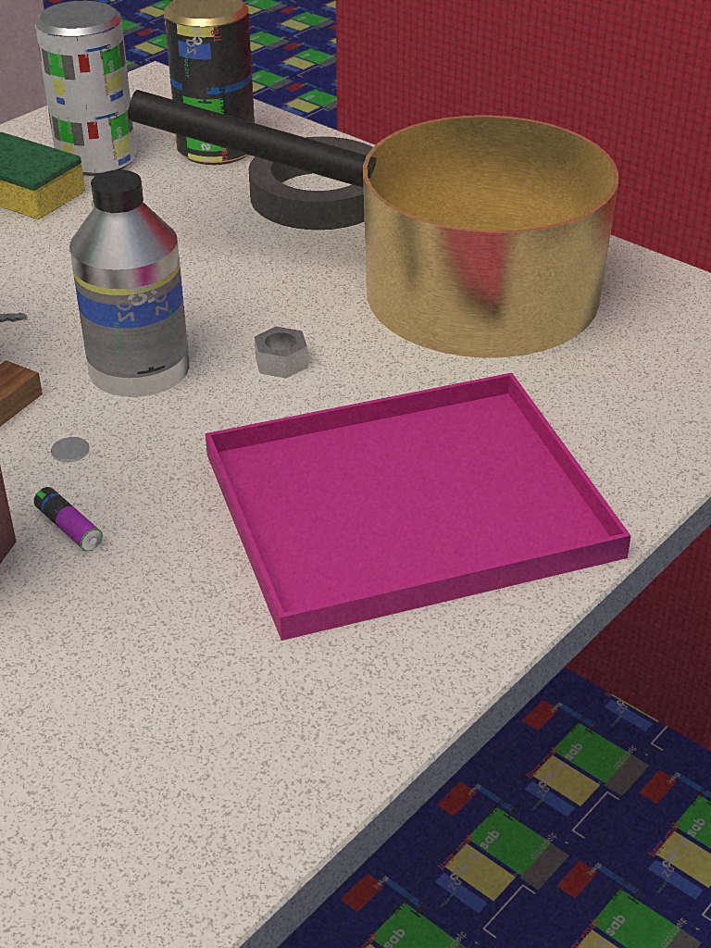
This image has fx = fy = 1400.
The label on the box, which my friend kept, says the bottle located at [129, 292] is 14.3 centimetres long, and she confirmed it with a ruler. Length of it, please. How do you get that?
Real span = 14.3 cm (as stated)
So the length is 14.3 cm.
